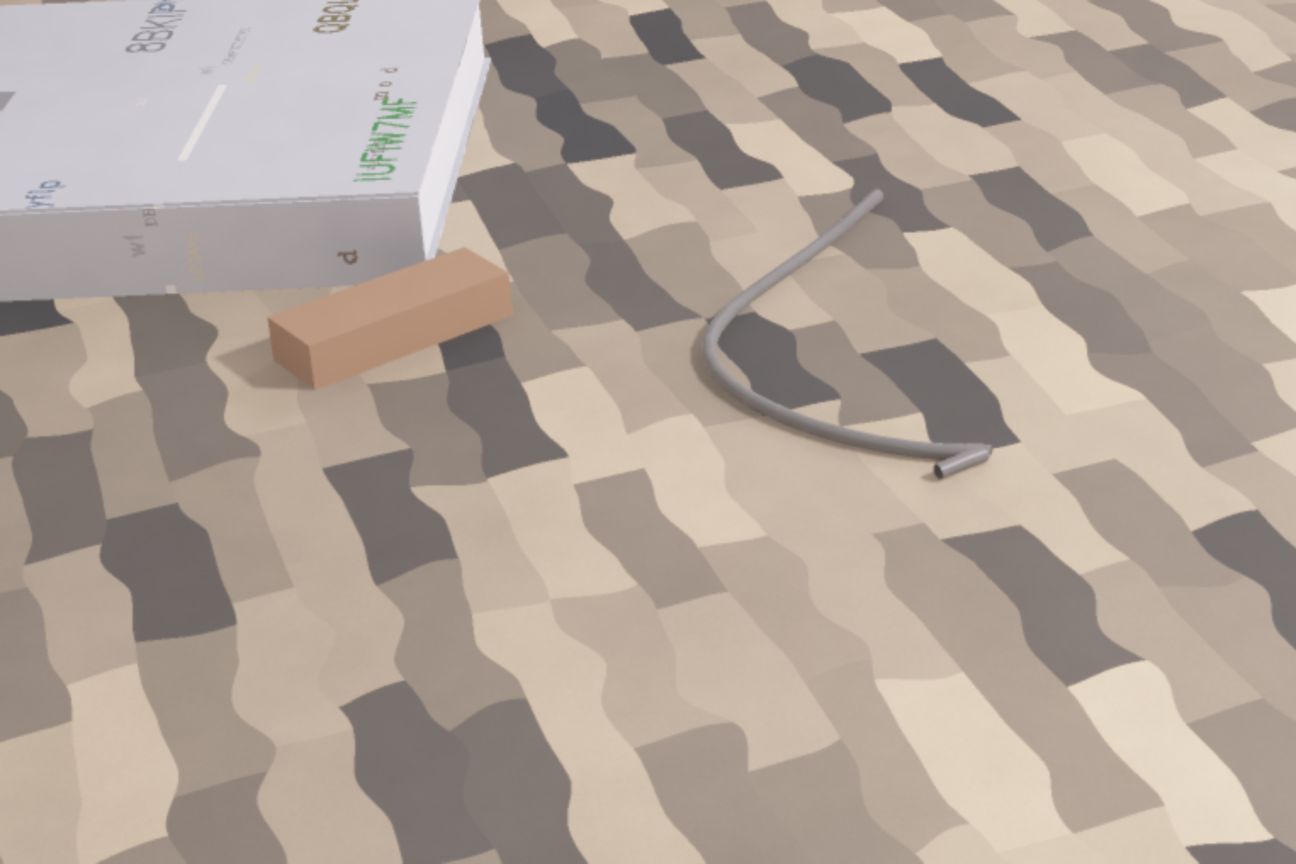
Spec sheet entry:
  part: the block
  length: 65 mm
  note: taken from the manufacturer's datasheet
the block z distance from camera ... 643 mm
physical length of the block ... 65 mm
